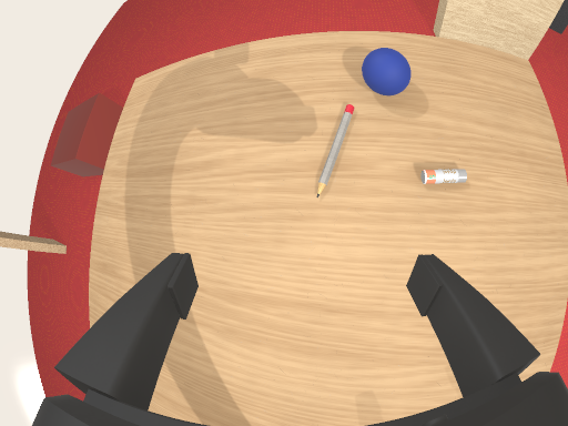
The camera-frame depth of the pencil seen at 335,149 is 24.3 cm.
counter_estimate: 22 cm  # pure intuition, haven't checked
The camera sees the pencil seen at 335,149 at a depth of 24.3 cm.
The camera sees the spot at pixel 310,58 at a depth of 28.3 cm.
